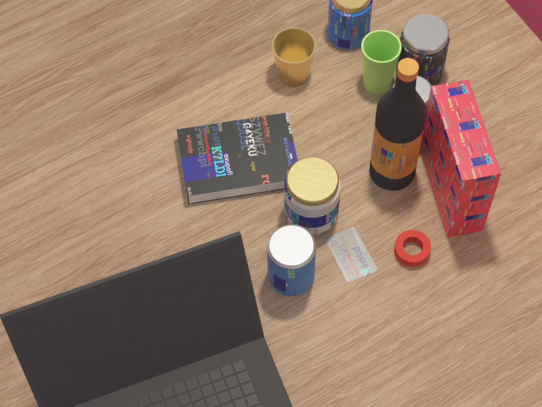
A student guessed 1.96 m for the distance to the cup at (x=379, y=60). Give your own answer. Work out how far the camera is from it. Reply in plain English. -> The distance between the lens and the cup at (x=379, y=60) is 2.03 m.
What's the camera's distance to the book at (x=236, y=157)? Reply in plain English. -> The depth at the book at (x=236, y=157) is 1.96 m.
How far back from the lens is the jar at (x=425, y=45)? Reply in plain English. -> Seen from the camera, the jar at (x=425, y=45) lies at a depth of 1.94 m.
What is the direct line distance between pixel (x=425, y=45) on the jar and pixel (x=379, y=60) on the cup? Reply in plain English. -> The distance from pixel (x=425, y=45) on the jar to pixel (x=379, y=60) on the cup is 0.11 m.
